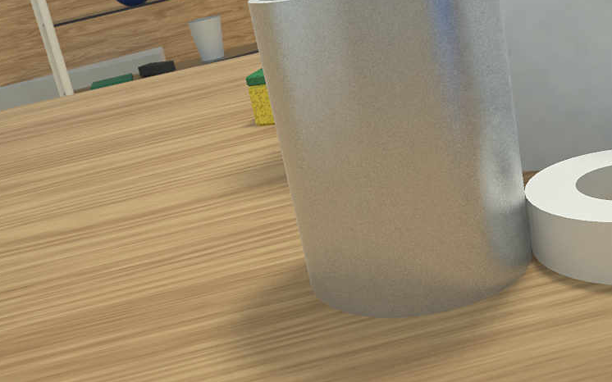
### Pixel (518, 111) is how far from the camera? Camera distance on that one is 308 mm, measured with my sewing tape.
Pixel (518, 111) is at a depth of 308 mm.

